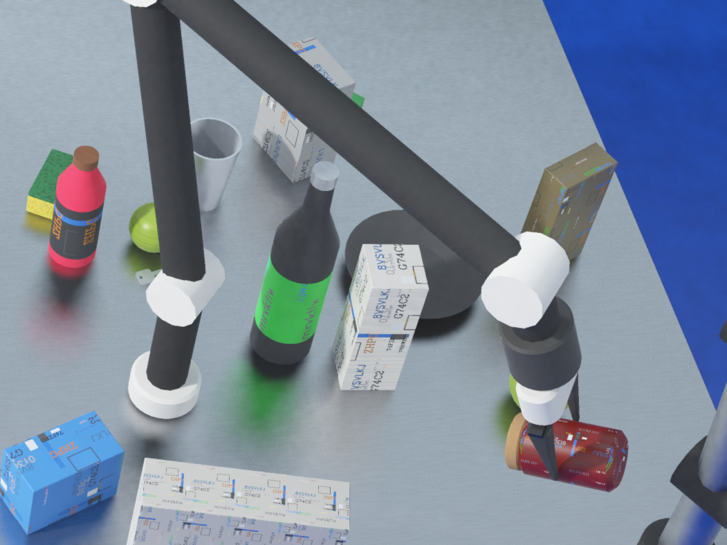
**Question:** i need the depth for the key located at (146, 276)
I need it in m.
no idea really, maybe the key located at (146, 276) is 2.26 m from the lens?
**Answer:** 2.71 m

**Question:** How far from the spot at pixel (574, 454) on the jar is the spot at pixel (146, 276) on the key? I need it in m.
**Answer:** 0.65 m

